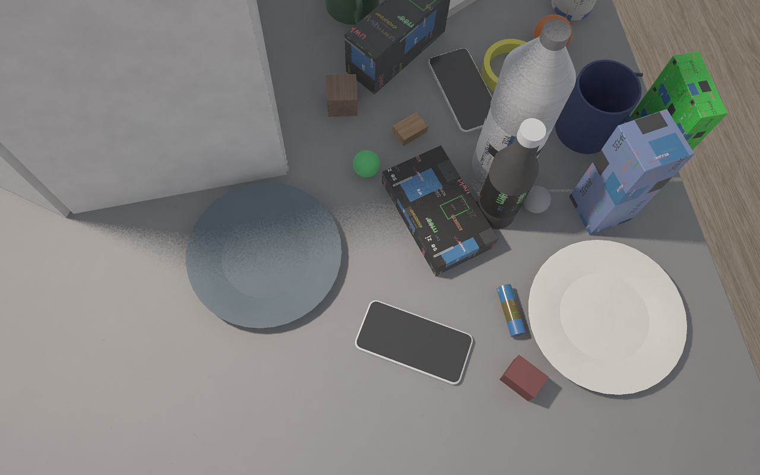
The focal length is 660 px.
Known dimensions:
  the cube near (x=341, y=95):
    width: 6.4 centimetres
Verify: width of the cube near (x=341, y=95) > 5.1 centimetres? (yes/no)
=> yes
